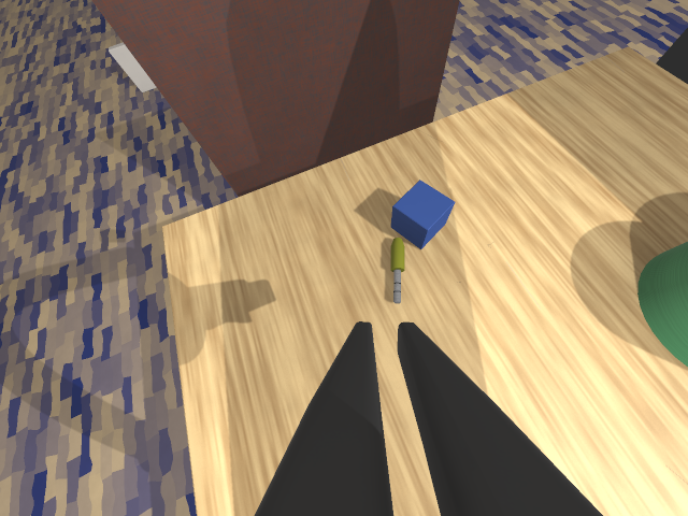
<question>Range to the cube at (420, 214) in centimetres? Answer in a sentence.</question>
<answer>The depth is 23cm.</answer>
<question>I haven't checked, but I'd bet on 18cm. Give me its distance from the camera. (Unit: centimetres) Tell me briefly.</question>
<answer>Roughly 23cm.</answer>
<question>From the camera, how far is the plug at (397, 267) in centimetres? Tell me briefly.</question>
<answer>Approximately 23.9cm.</answer>
